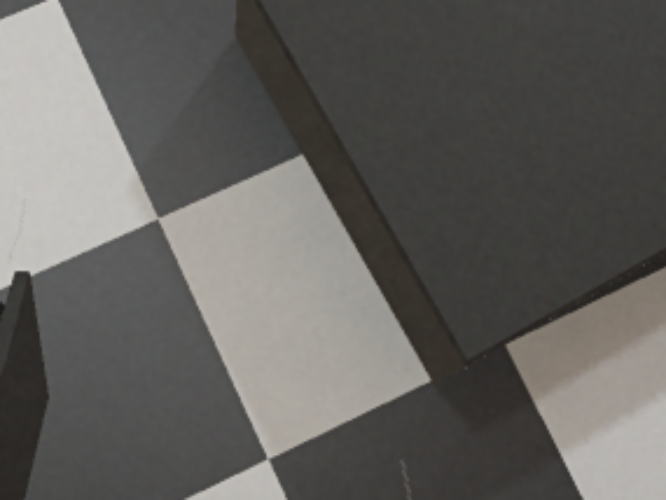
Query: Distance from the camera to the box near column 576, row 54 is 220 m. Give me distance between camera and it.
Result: I think there's been a mix-up: it looks like 221 mm, not 220 m.
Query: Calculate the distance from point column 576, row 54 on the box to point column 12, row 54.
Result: Estimated: 100 mm.
